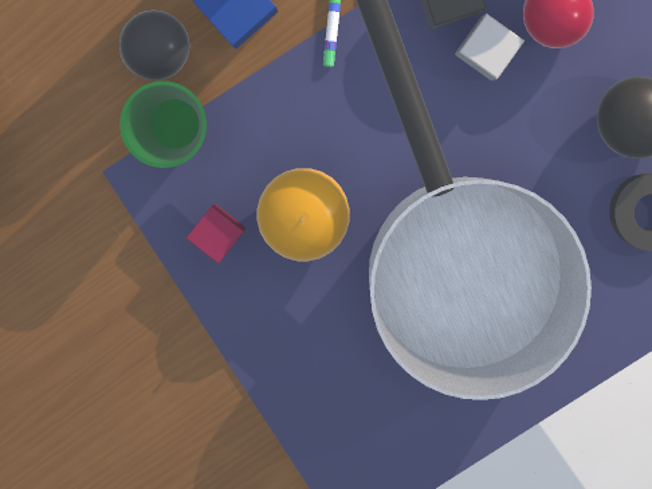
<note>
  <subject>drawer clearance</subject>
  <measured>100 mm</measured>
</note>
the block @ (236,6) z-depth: 939 mm
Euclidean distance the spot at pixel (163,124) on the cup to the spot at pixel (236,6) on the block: 122 mm
